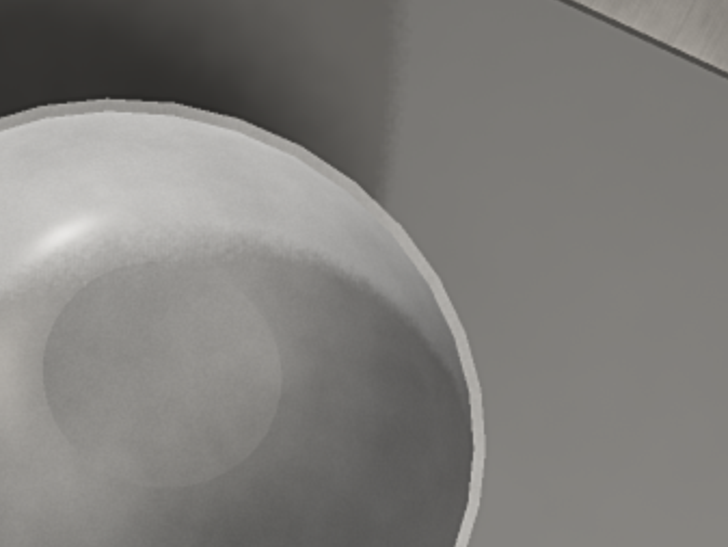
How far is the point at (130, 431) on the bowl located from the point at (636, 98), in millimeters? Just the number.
185
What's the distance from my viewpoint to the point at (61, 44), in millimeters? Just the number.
331
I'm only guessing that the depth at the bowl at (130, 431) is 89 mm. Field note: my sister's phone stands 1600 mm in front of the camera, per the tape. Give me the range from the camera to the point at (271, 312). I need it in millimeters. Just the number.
348
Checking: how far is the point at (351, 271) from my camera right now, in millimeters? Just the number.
326
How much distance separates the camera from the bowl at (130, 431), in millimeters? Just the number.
357
